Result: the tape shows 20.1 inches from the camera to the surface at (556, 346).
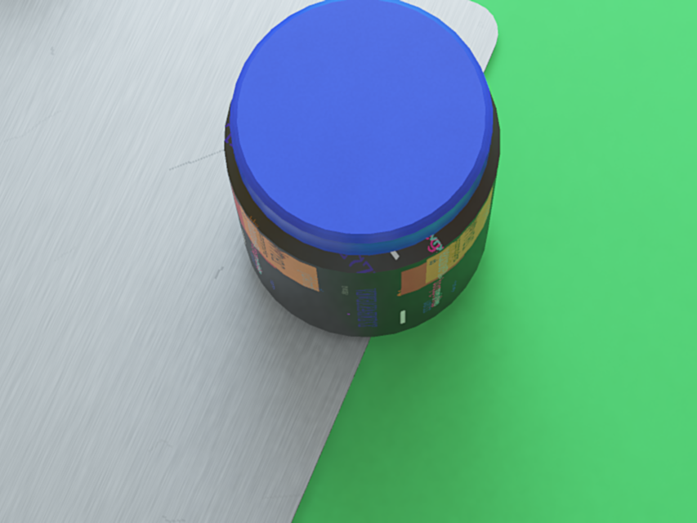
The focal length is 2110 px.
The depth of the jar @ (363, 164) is 17.2 inches.
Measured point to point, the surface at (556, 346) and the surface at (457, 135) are 3.5 inches apart.
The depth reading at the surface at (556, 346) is 20.1 inches.
